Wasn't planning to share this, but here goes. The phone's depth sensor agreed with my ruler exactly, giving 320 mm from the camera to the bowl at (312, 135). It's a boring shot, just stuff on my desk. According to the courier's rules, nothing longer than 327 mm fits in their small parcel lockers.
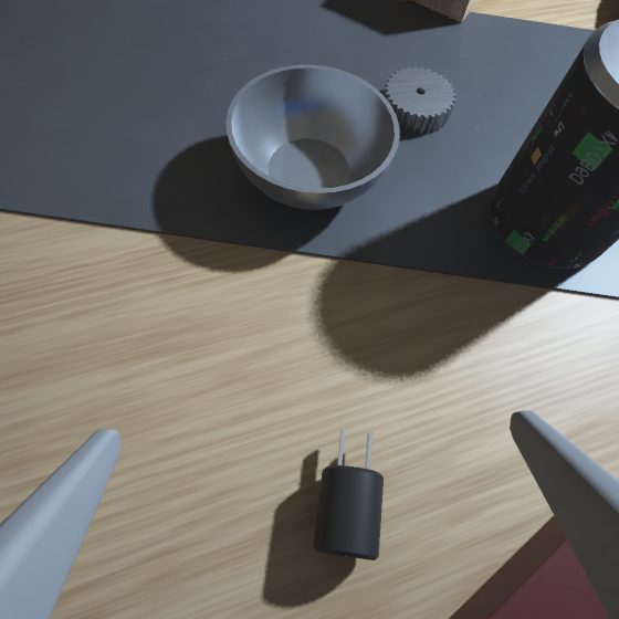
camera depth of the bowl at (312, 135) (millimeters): 320
